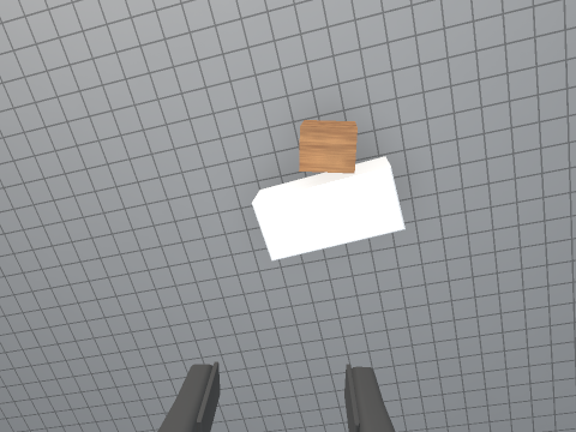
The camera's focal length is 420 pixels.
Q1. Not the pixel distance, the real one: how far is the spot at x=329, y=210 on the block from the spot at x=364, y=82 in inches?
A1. 4 inches

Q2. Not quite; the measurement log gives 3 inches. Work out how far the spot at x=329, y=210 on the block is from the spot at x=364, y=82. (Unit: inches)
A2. 3 inches

